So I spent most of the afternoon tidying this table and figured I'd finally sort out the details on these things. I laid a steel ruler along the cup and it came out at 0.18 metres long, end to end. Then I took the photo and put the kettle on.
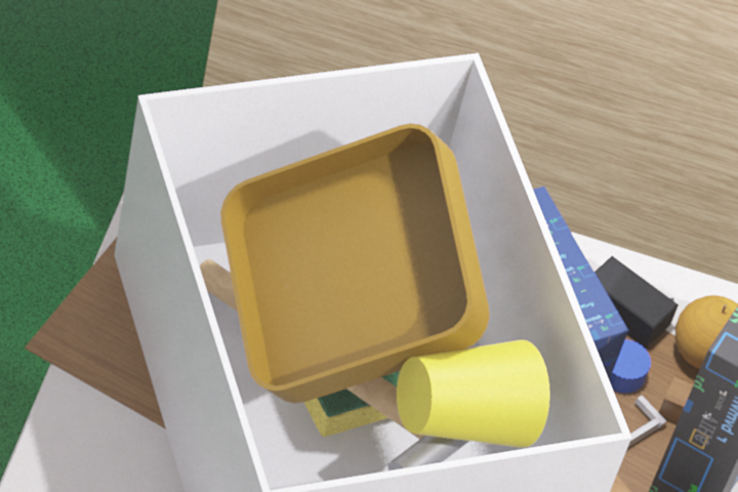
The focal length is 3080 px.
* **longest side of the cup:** 0.18 metres
